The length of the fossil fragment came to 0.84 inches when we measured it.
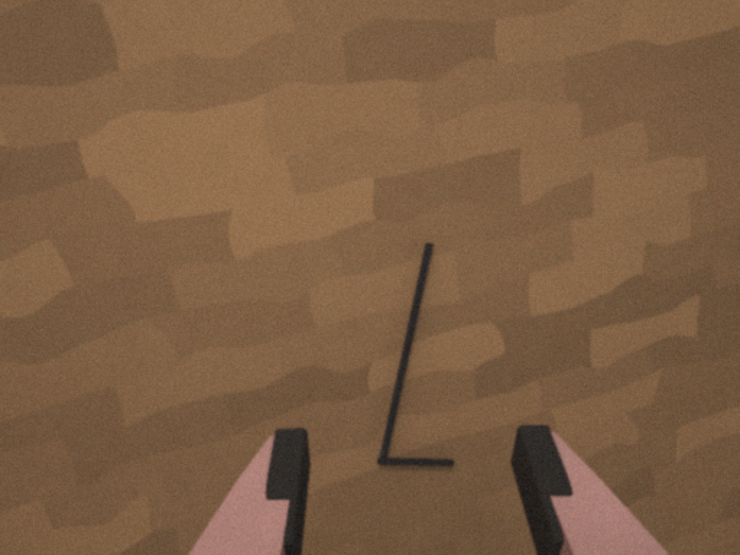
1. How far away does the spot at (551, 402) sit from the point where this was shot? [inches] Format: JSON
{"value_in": 8.4}
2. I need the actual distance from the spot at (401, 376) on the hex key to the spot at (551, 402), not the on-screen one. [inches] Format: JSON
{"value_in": 2.7}
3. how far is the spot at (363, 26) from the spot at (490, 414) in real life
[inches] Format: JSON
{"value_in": 5.7}
